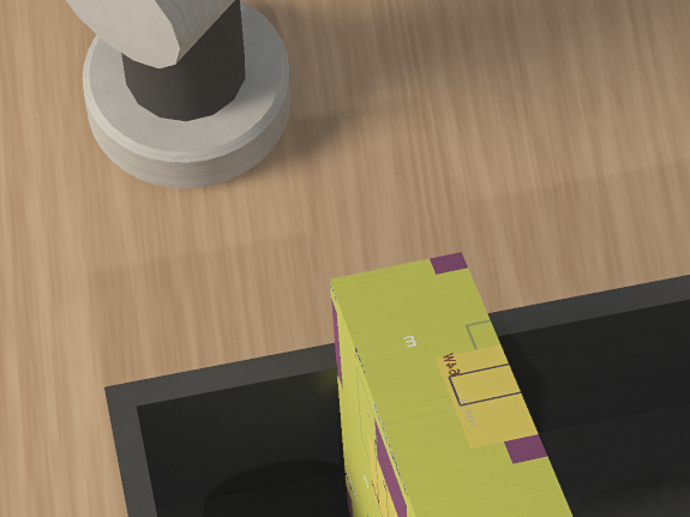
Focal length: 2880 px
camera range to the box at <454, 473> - 1.2 metres
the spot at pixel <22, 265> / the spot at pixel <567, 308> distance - 0.3 metres
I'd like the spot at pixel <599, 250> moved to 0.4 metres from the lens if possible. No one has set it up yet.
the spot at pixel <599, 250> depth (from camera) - 1.5 metres
